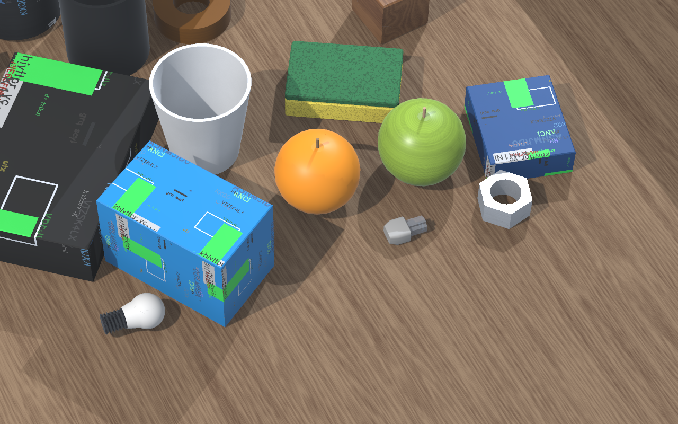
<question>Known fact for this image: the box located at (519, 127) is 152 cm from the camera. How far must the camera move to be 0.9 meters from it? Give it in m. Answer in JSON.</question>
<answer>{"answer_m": 0.62}</answer>
